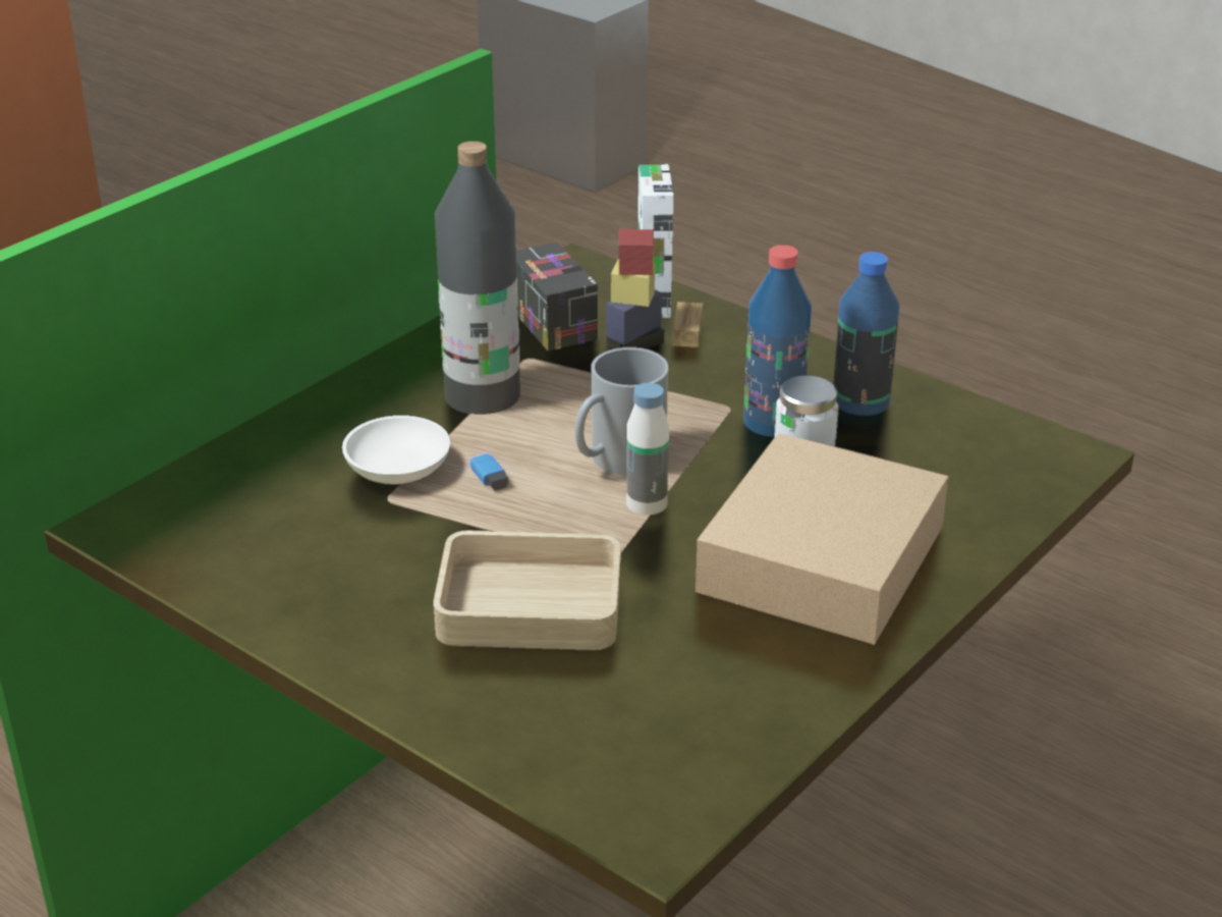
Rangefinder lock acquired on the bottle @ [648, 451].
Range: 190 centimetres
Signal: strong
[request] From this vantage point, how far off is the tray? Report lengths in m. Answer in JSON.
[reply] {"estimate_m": 1.83}
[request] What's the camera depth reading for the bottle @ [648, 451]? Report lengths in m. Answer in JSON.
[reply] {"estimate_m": 1.9}
